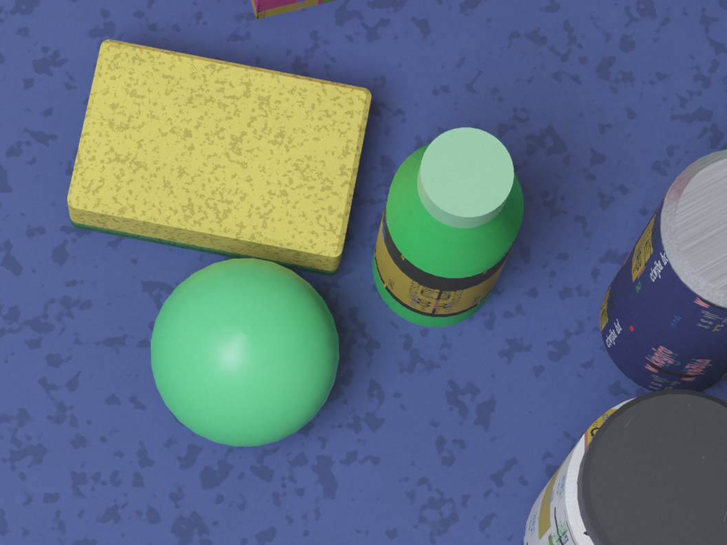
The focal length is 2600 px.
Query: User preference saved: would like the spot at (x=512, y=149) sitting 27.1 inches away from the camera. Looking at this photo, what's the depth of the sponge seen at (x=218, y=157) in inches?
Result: 36.1 inches.
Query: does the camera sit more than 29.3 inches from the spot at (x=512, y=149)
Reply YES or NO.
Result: YES.
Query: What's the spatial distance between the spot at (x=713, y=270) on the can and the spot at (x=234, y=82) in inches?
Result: 8.1 inches.
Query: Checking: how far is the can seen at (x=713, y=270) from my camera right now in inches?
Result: 31.8 inches.
